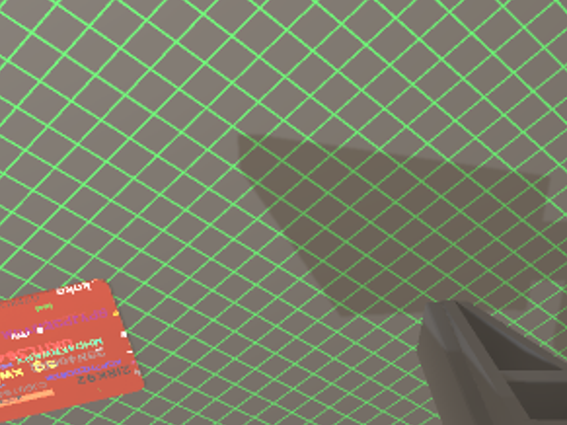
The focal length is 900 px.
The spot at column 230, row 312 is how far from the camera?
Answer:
0.279 m.
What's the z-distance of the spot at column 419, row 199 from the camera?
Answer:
0.263 m.
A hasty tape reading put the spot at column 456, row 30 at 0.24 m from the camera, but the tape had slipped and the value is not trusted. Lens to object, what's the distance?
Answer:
0.227 m.
